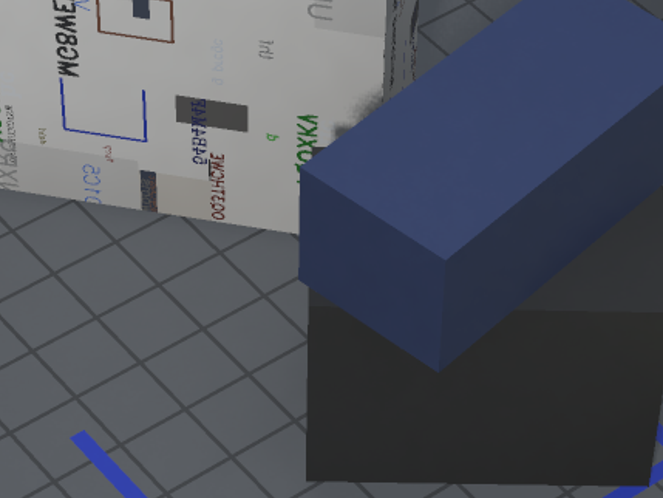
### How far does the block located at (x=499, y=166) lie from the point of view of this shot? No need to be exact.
0.44 m

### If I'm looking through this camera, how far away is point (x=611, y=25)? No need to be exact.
0.46 m

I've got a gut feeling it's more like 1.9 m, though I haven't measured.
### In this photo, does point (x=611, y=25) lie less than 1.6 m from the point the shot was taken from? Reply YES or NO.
YES

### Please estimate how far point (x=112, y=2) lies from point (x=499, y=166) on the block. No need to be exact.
0.09 m

